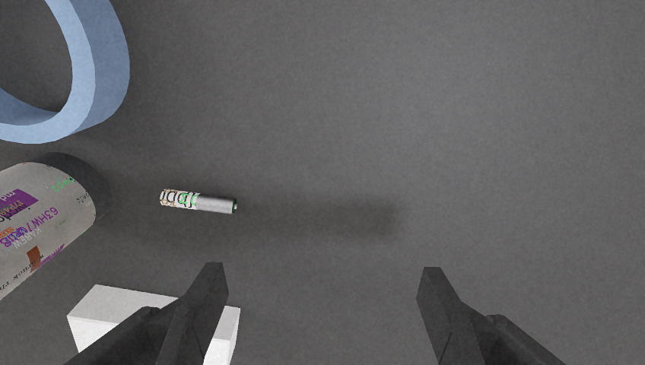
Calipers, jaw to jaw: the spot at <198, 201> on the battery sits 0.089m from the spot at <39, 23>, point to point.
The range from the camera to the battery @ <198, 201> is 0.132m.
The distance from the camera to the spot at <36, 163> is 0.118m.
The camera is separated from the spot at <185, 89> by 0.114m.
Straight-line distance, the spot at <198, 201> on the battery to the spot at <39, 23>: 0.089m.
